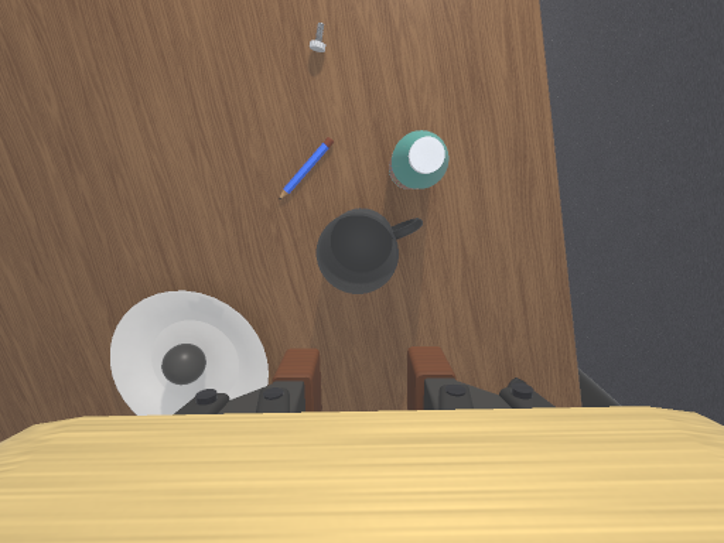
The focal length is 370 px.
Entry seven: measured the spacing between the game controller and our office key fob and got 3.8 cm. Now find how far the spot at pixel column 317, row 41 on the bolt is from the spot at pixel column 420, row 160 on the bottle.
24 cm.
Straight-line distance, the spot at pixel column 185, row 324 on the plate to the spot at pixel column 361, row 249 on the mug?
27.8 cm.
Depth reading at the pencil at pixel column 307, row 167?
48.3 cm.
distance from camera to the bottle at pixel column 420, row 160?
31.9 cm.
